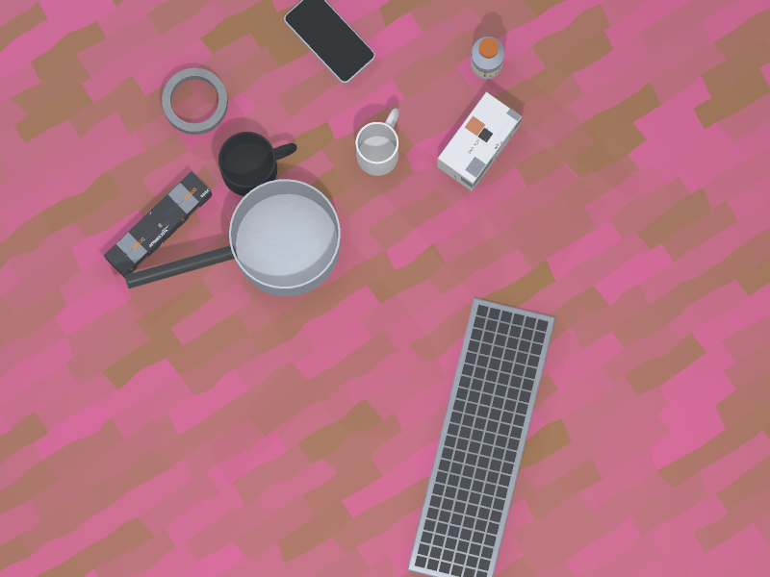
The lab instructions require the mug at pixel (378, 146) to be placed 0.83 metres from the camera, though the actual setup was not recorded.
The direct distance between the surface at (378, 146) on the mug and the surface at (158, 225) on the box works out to 0.37 metres.
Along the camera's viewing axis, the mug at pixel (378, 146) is 4.66 metres out.
